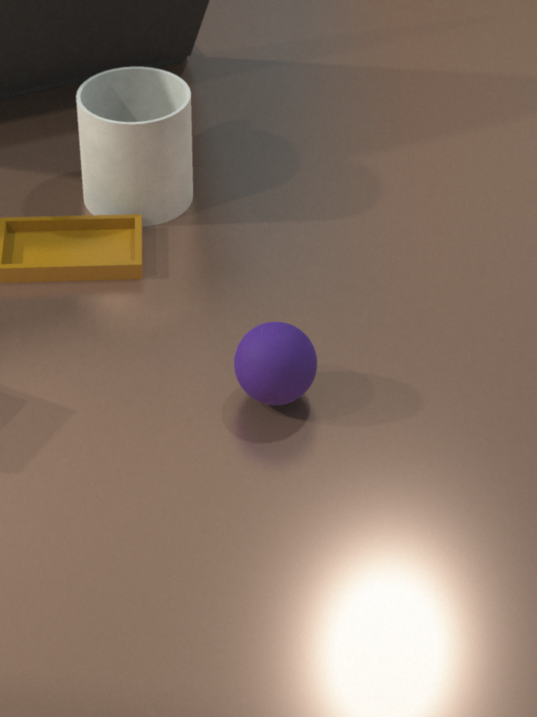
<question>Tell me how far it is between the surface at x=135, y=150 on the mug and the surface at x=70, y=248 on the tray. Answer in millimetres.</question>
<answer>91mm</answer>
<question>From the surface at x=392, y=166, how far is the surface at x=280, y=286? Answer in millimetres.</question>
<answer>194mm</answer>
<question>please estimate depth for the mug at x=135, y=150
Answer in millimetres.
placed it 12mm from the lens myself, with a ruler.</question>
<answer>About 1242mm, going by the photo. Is 12mm a typo?</answer>
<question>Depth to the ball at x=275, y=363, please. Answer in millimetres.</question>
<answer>1081mm</answer>
